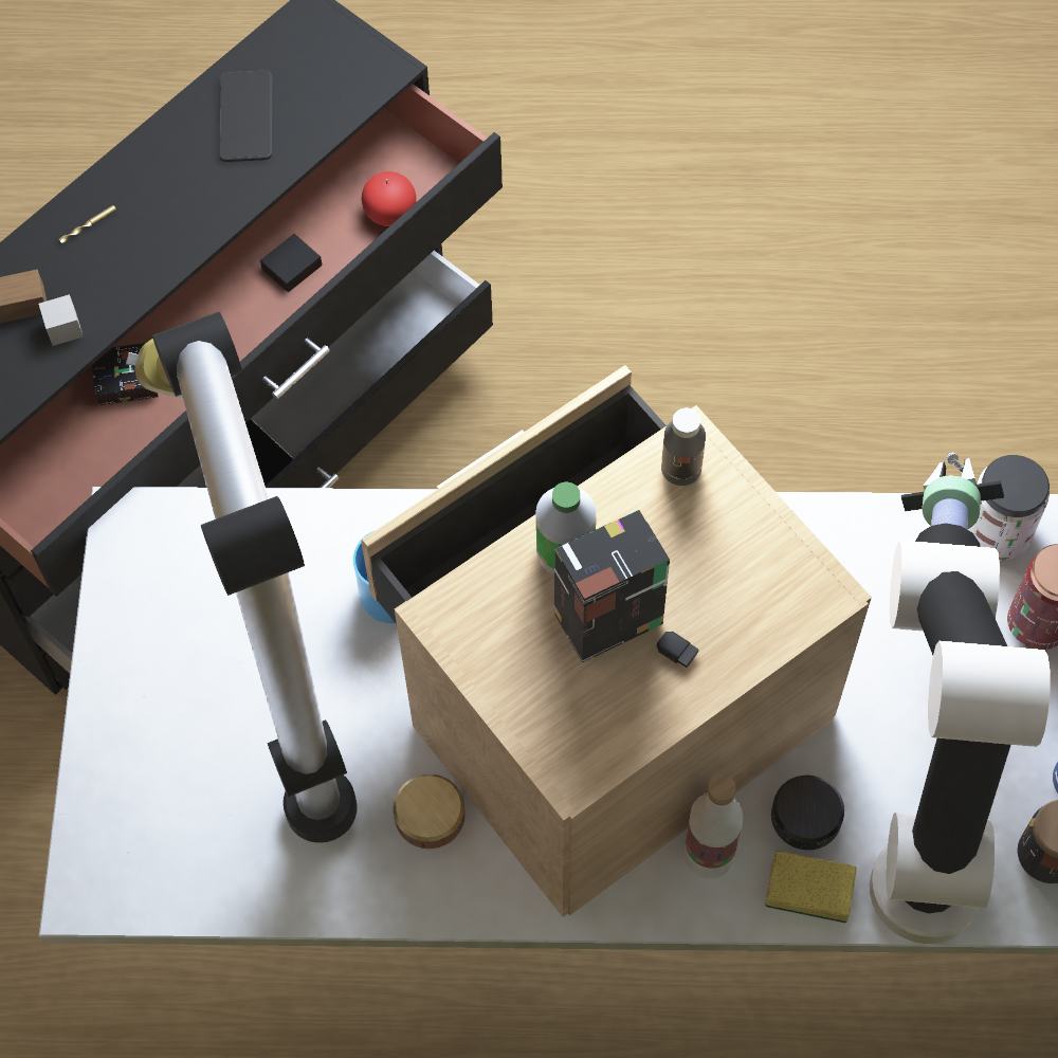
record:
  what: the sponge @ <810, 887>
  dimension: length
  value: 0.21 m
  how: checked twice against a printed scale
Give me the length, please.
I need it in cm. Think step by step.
Actual span = 21.0 cm, as given
Answer: 21.0 cm
